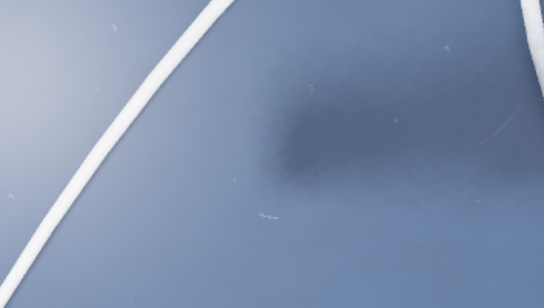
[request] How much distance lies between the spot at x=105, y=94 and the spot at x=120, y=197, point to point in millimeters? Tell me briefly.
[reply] 45 mm
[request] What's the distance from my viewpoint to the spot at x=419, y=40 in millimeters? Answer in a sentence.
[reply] The depth is 245 mm.
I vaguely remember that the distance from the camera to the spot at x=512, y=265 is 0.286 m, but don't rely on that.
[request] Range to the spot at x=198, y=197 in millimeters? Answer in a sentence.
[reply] It's about 257 mm away.
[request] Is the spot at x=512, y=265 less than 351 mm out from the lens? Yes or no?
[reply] Yes
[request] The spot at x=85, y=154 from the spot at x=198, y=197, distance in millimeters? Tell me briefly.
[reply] Around 50 mm, point to point.
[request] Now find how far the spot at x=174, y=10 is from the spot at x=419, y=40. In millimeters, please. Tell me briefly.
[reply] Just about 96 mm.
